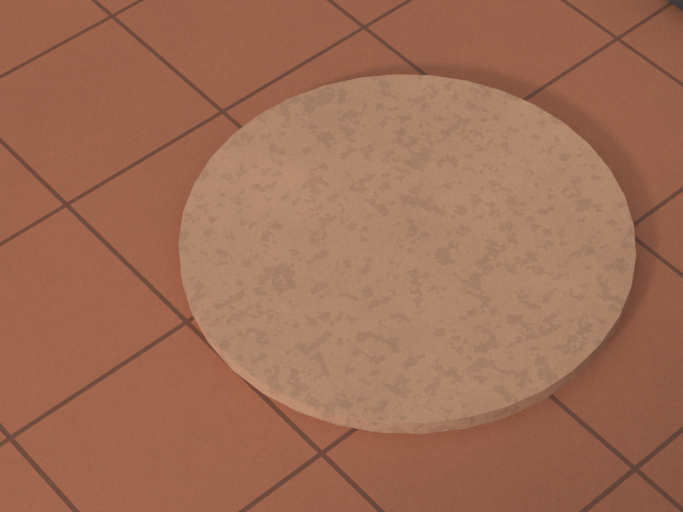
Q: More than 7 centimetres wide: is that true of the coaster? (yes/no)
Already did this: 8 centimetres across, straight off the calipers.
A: yes
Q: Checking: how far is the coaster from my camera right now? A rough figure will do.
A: 30 centimetres
